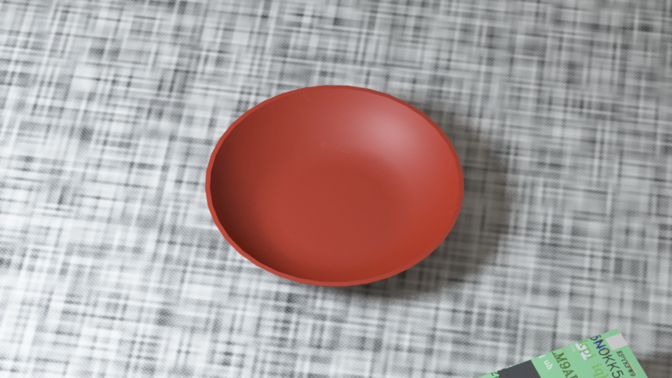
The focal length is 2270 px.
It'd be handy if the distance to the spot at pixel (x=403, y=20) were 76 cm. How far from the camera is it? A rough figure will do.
about 152 cm
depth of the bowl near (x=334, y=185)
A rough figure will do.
about 143 cm
